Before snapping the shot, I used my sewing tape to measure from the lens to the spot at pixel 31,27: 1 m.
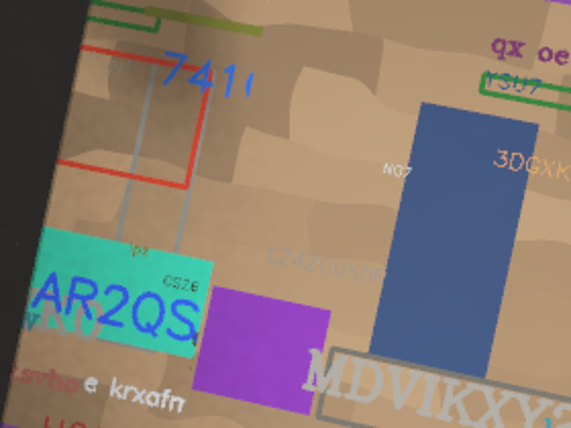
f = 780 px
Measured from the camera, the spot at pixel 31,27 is 1 m away.
